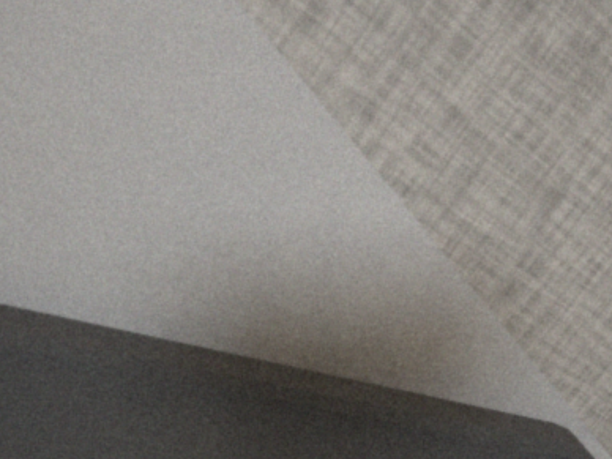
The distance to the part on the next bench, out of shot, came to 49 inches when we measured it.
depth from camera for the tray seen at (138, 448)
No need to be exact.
6 inches
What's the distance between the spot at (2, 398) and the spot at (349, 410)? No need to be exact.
3 inches
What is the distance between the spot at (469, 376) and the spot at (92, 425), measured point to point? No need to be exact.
4 inches
